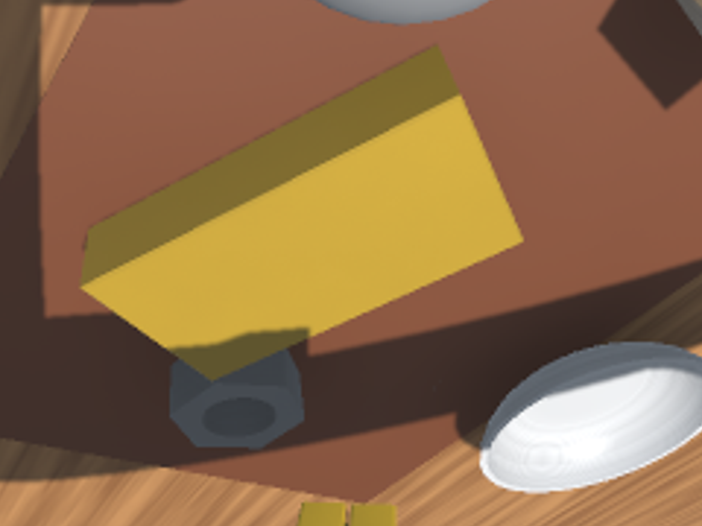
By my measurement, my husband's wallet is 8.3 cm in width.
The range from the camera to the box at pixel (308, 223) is 15.8 cm.
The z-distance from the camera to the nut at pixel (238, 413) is 23.3 cm.
